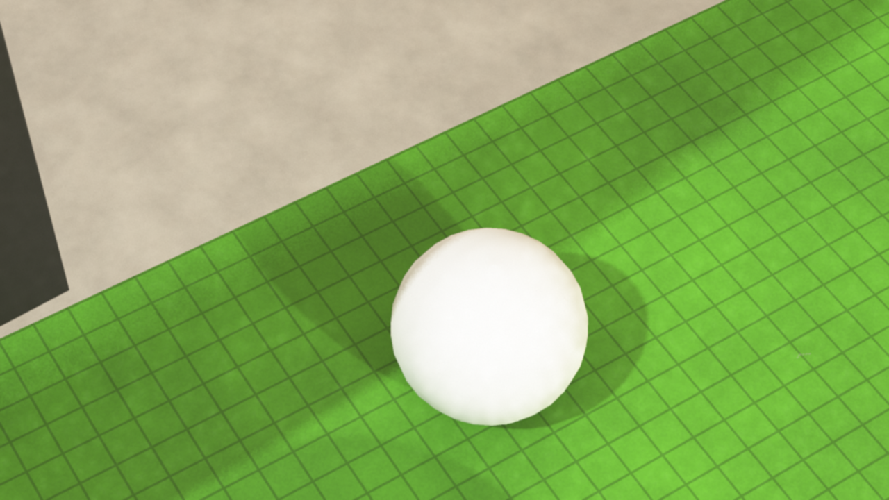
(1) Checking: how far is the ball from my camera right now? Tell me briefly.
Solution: Close to 39.7 centimeters.
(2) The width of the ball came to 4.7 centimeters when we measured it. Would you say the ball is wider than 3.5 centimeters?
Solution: yes
